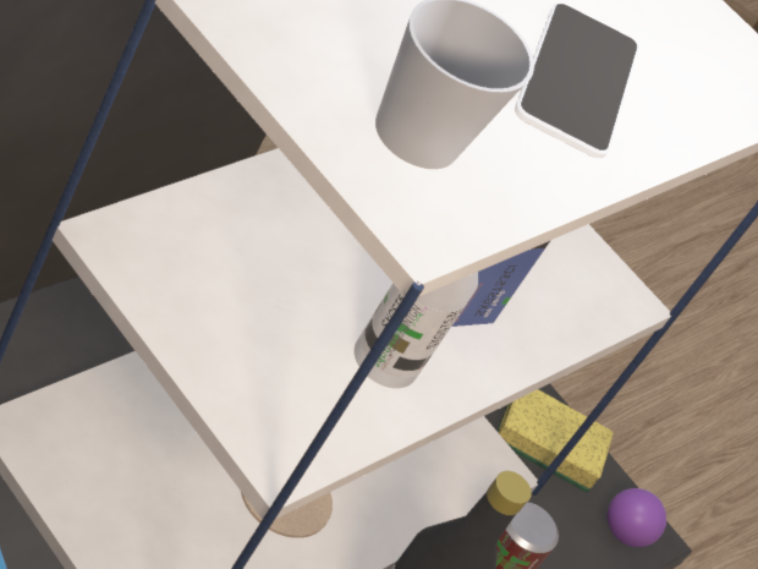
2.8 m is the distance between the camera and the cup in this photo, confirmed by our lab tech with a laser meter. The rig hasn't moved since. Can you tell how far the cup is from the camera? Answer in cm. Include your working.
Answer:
Depth = 280.0 cm (from the question)
So the depth is 280.0 cm.
